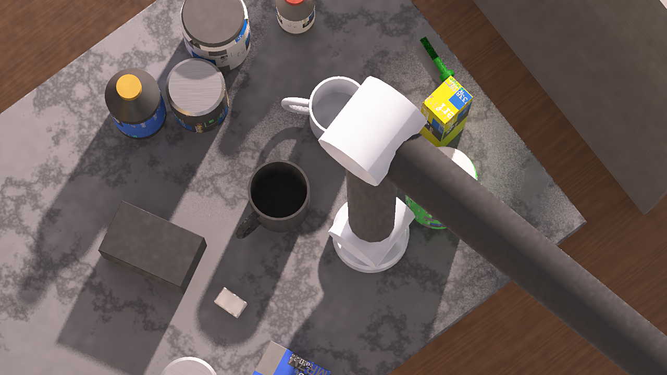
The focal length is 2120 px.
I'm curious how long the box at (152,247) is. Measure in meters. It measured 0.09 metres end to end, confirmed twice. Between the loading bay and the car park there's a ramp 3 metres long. According to the information above, 0.09 metres.
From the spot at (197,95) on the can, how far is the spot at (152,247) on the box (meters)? It comes to 0.15 metres.
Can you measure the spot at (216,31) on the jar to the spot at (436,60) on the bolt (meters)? 0.23 metres
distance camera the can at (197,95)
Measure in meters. The camera is 1.97 metres from the can at (197,95).
